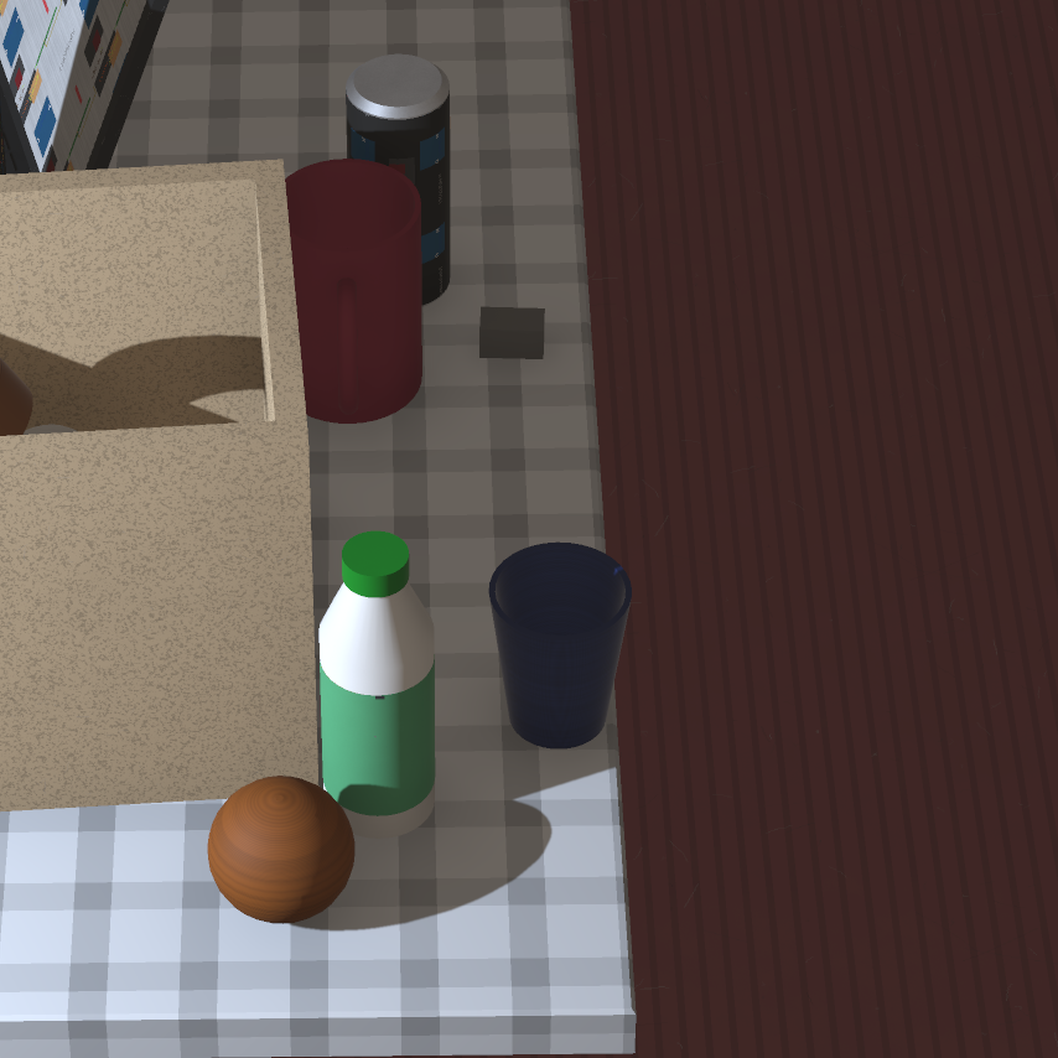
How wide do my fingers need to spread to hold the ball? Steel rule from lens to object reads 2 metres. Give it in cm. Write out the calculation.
Depth ≈ 200.0 cm (as stated)
Edge pixels: (215, 882), (346, 817)
Span in the image = √((346 - 215)² + (882 - 817)²) = 146 px
Focal length ≈ 4520 px
Real span = depth · span in the image / focal length = 200.0 · 146 / 4520 = 6.5 cm
